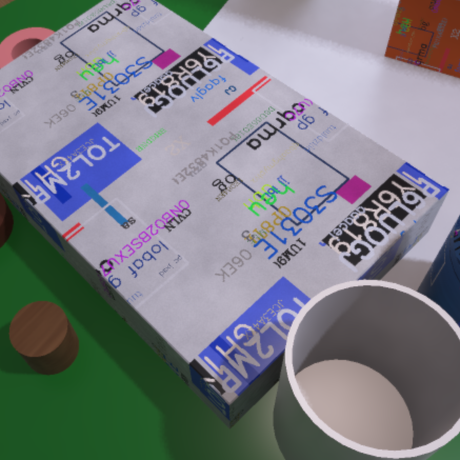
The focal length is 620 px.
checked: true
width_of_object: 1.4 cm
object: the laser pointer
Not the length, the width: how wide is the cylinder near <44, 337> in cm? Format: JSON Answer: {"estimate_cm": 3.5}
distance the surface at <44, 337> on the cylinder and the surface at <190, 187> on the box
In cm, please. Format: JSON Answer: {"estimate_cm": 13.3}
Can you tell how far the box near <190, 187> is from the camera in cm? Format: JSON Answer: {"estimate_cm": 40.7}
